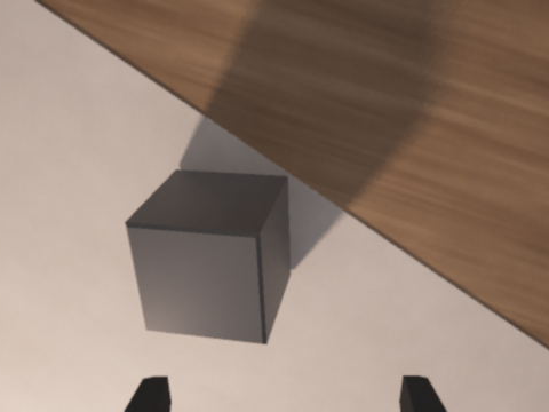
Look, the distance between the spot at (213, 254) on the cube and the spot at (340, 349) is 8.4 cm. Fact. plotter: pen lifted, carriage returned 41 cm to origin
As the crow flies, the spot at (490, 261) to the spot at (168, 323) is 10.7 cm.
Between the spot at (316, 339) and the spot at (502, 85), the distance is 11.5 cm.
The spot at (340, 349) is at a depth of 20.5 cm.
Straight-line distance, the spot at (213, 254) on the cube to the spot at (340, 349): 8.4 cm.
